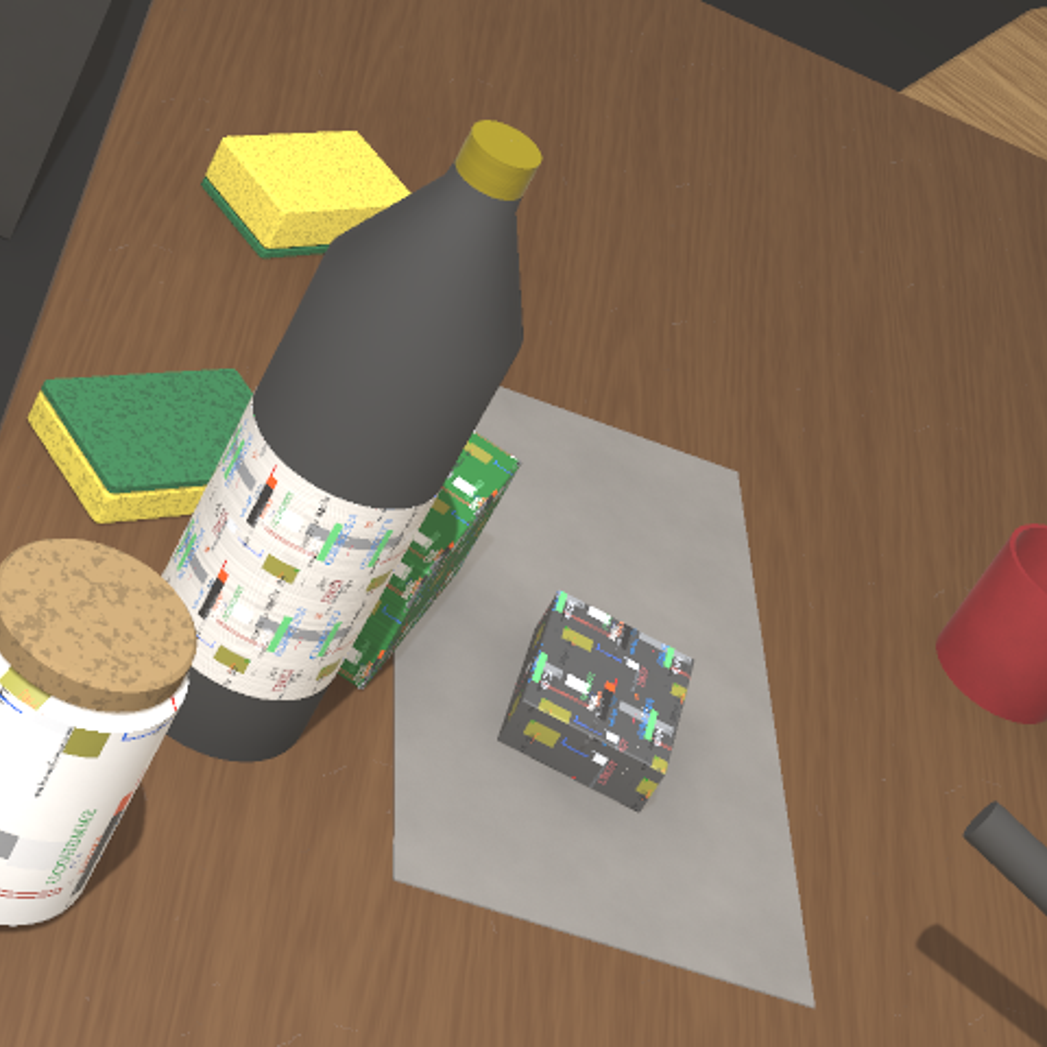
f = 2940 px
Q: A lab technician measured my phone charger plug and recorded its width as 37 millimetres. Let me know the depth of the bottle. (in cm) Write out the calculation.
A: Actual size ≈ 8.5 cm
Endpoints: (256, 389), (440, 483)
Size in the image = √((440 − 256)² + (483 − 389)²) = 207 px
Depth = focal length × actual size ÷ size in the image = 2940 × 8.5 ÷ 207 = 120.7 cm
